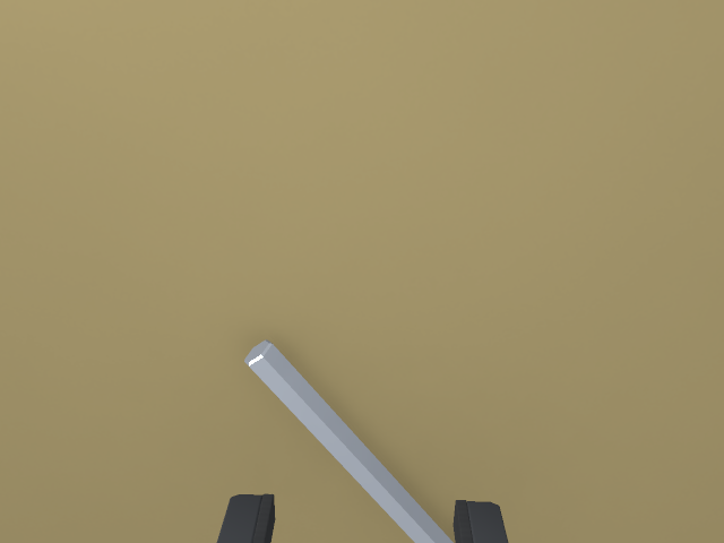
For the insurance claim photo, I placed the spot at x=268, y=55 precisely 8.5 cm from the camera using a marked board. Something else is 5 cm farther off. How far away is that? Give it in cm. 13.5
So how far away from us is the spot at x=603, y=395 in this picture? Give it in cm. 10.6
